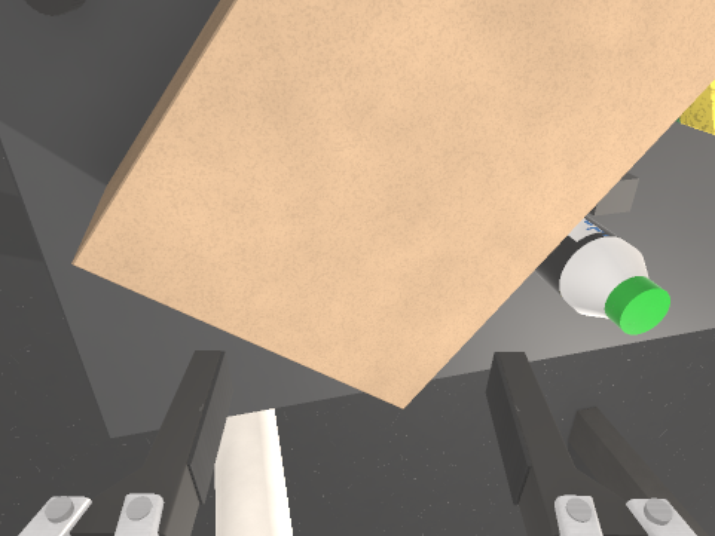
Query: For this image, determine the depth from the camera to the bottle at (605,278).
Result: 28.2 cm
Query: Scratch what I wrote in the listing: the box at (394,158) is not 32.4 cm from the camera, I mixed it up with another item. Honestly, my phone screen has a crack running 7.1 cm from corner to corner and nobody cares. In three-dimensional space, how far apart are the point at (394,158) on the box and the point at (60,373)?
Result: 118.3 cm
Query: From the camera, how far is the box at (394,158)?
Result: 21.5 cm
